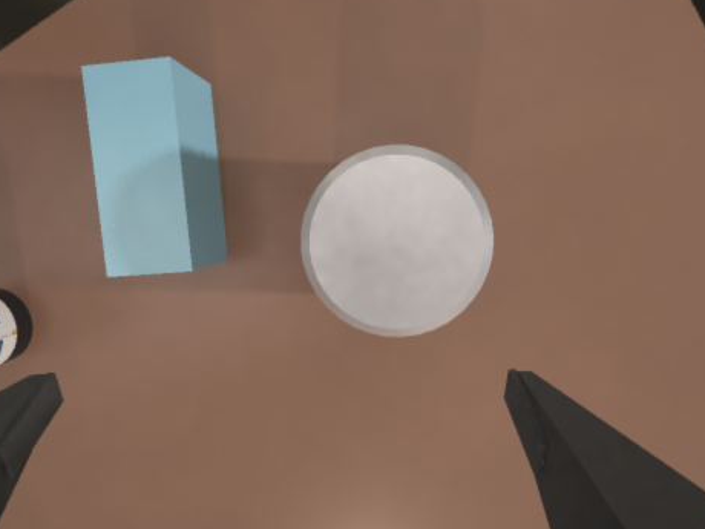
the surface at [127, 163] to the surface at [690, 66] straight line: 29.5 cm
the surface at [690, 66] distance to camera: 29.9 cm
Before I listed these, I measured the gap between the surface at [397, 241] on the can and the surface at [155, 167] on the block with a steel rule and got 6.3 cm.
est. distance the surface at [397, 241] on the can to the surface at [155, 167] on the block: 6.3 cm
